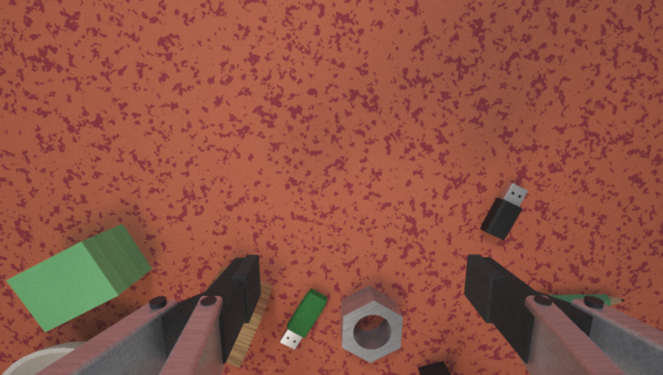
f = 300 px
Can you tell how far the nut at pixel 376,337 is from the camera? roughly 210 mm
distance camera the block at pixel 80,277 roughly 169 mm
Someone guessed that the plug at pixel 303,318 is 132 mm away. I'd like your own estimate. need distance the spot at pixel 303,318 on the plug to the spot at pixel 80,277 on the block roughly 132 mm
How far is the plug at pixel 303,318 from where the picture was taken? roughly 208 mm
